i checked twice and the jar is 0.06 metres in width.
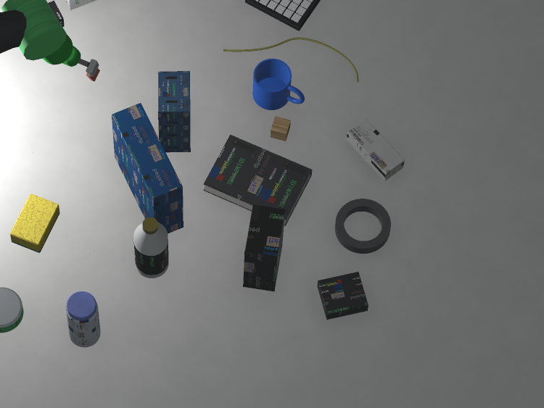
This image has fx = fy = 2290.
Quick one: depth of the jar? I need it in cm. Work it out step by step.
Physical size = 6.0 cm (as stated)
Endpoints: (67, 320), (98, 317)
Size in pixels = √((98 − 67)² + (320 − 317)²) = 31 px
Distance = focal length × physical size ÷ size in pixels = 2290 × 6.0 ÷ 31 = 443.2 cm
